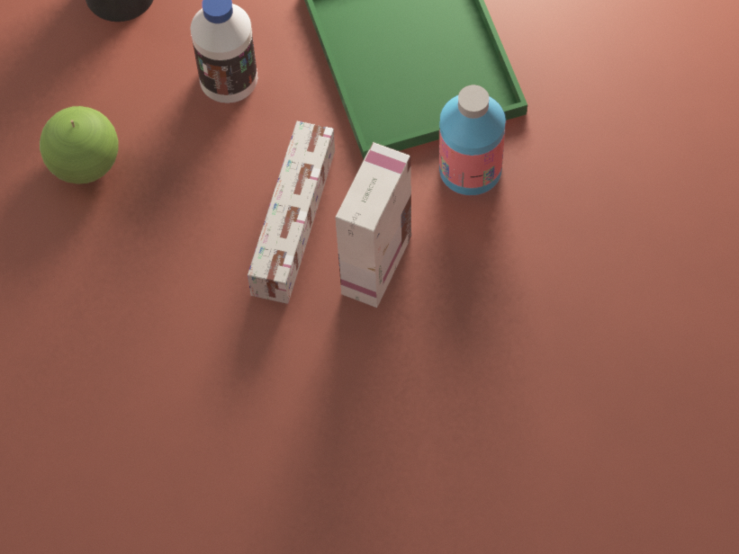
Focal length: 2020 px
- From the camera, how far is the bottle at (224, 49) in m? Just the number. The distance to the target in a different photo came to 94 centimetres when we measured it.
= 2.02
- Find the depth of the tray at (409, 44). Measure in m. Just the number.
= 2.13
